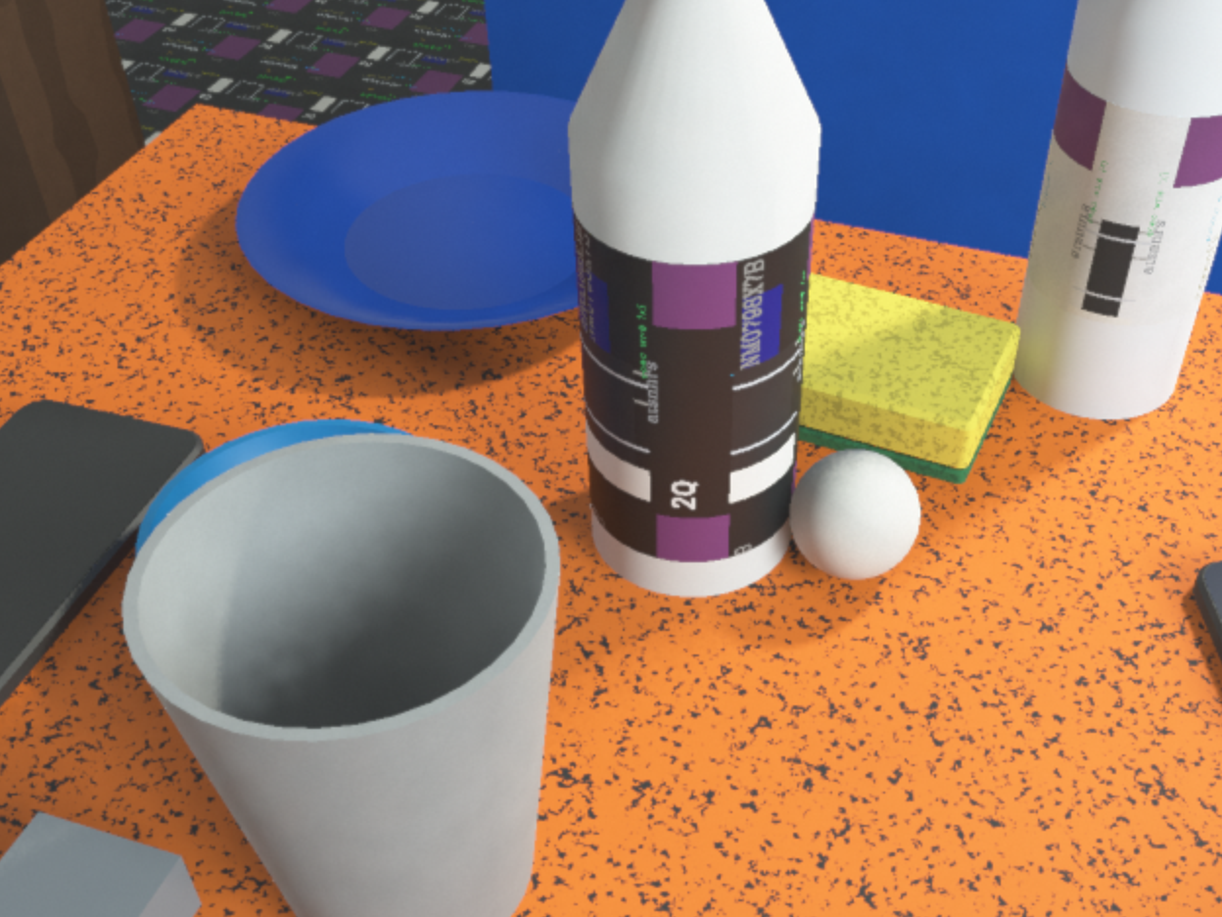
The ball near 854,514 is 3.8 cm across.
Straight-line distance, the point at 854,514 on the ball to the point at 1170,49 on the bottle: 16.2 cm.
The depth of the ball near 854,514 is 43.3 cm.
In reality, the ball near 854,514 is 3.8 cm wide.
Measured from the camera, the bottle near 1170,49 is 42.4 cm away.
